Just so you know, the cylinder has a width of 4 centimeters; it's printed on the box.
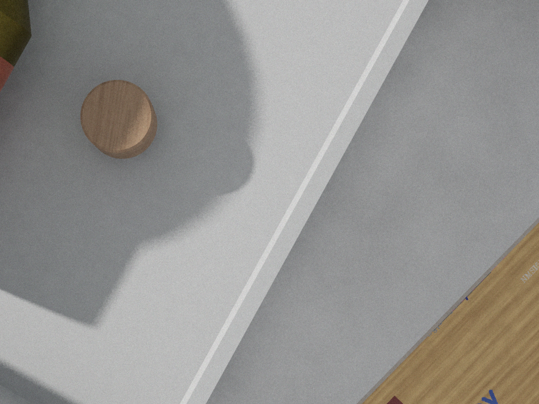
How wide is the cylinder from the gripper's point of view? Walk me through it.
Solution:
True size ~ 4.0 cm, as given
No estimate is needed, so the answer is 4.0 cm.
